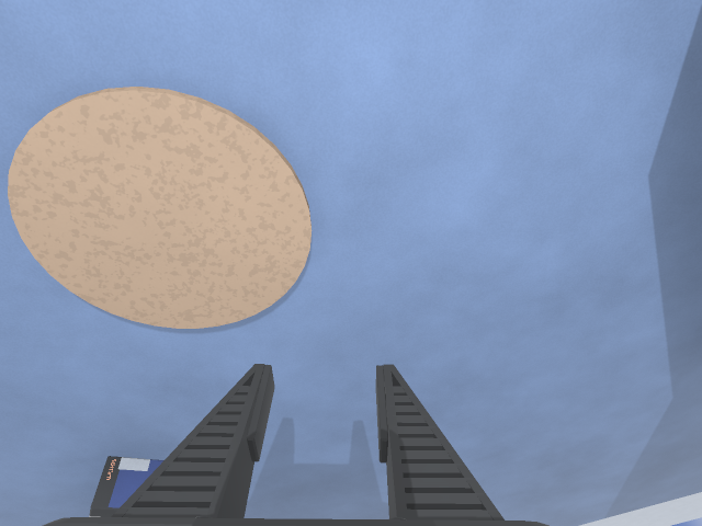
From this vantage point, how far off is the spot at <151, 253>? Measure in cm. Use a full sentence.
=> The camera depth at the spot at <151, 253> is 16 cm.
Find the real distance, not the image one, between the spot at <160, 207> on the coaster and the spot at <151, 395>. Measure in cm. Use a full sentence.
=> A straight line from the spot at <160, 207> on the coaster to the spot at <151, 395> would be 12.3 cm long.
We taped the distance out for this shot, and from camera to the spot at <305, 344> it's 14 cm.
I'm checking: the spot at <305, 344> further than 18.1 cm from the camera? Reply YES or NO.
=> NO
